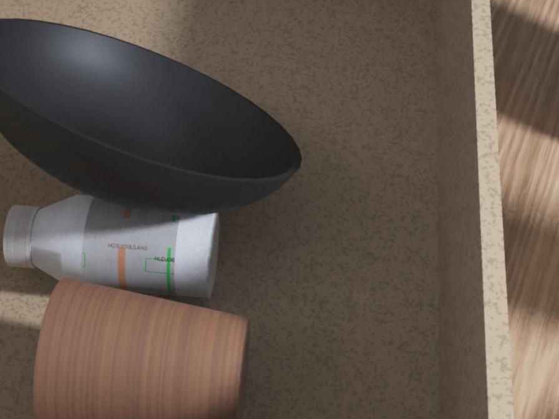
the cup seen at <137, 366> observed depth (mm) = 409
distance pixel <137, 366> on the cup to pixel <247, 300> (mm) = 103
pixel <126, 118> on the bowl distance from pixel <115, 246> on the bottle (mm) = 93
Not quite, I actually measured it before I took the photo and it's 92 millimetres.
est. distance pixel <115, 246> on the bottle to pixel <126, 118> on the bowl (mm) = 92
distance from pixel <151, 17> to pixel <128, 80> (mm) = 93
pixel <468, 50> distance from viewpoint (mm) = 456
